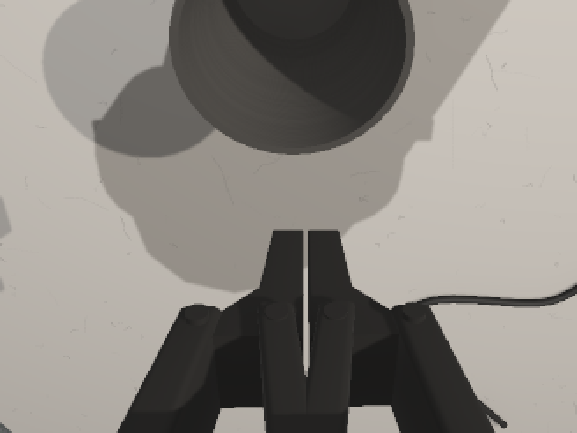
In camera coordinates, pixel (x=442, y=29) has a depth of 29 centimeters.
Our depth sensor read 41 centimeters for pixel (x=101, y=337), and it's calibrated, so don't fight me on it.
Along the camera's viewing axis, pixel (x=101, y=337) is 41 centimeters out.
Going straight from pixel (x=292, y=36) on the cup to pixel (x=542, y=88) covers 12.5 centimeters.
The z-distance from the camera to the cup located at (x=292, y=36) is 28.4 centimeters.
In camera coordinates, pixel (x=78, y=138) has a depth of 32.3 centimeters.
